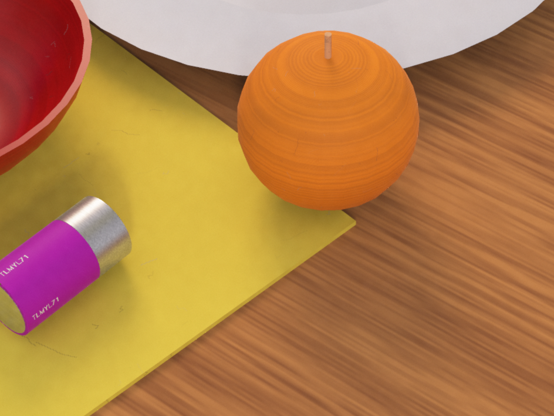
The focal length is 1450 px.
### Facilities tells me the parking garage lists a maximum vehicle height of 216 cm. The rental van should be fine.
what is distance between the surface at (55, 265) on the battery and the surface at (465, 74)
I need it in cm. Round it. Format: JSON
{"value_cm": 20}

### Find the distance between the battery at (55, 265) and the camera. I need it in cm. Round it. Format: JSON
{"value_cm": 50}

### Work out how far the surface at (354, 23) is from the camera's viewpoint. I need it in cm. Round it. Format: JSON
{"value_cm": 61}

